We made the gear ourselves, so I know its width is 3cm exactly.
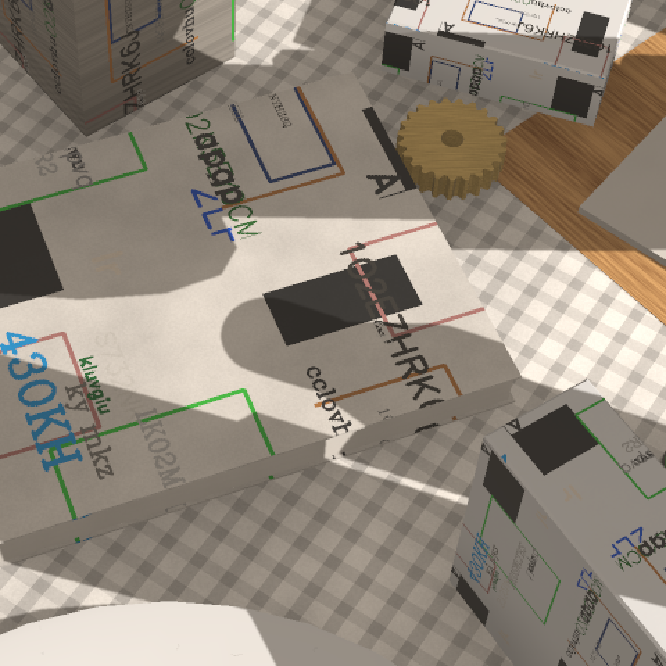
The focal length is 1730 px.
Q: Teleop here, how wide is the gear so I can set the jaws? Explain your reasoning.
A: Physical size ≈ 3.0 cm (your figure)
Answer: 3.0 cm
